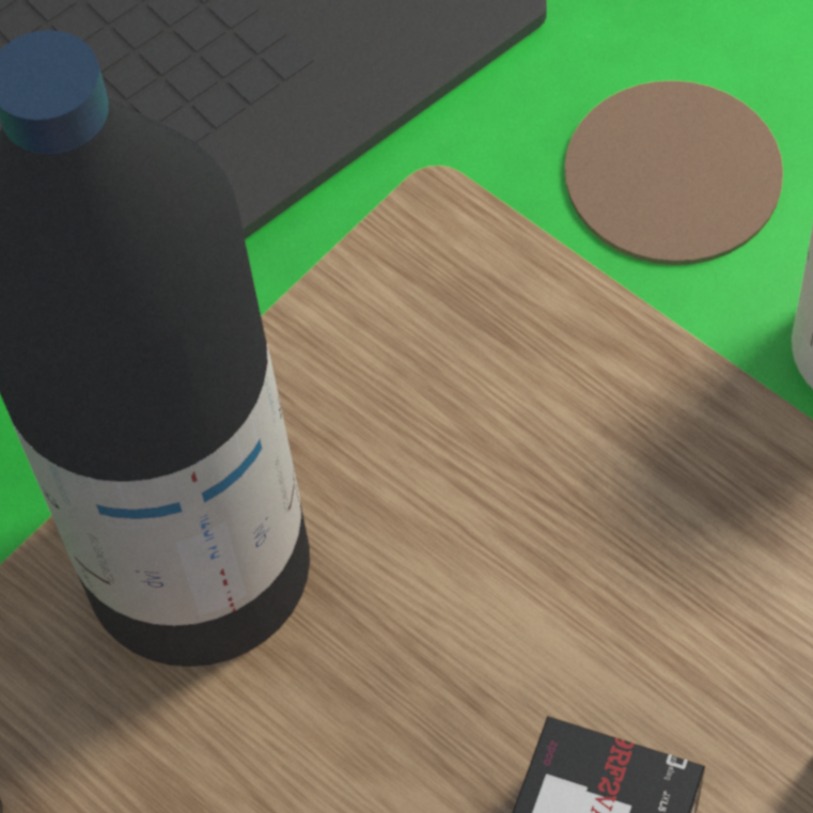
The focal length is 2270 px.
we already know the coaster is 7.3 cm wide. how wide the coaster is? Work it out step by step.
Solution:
Physical span = 7.3 cm (given)
Answer: 7.3 cm
